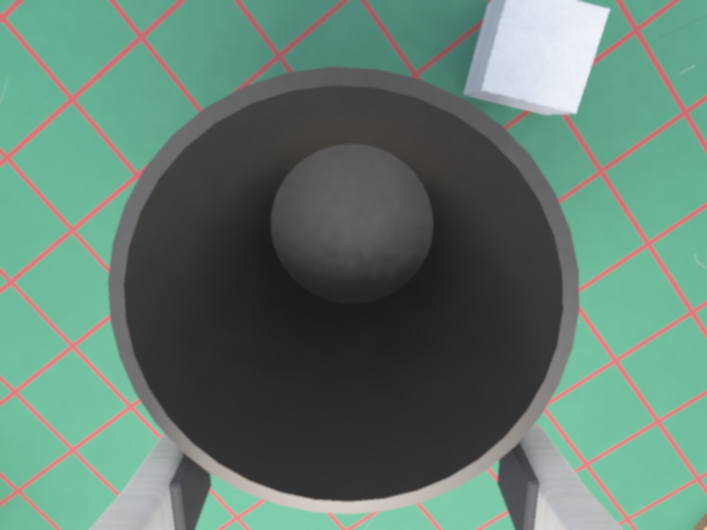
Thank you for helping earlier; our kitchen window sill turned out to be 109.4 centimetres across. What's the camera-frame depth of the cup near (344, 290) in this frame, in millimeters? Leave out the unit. 195
